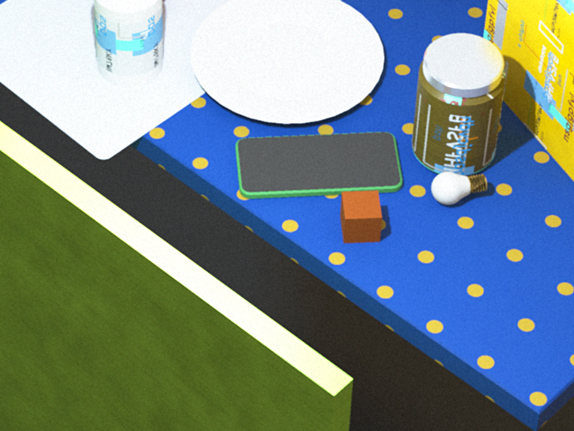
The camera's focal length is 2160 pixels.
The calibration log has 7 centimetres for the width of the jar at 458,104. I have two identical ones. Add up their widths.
14 centimetres
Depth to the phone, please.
~185 centimetres
